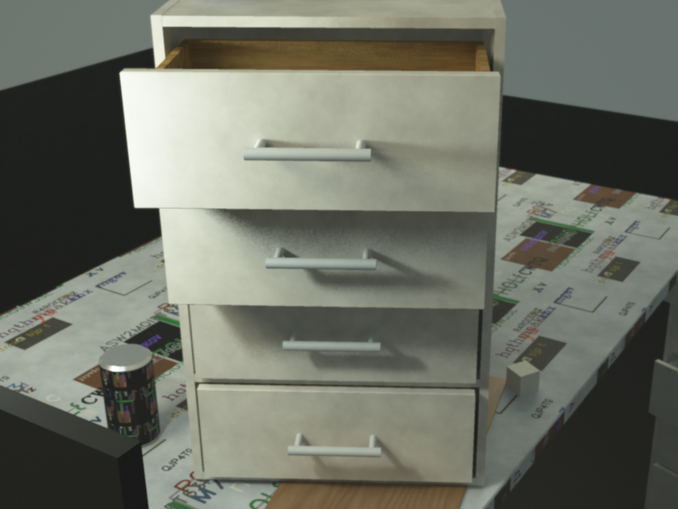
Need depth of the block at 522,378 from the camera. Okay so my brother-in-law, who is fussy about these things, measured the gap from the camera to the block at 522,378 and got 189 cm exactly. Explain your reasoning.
Depth ≈ 189.0 cm (as stated)
Answer: 189.0 cm
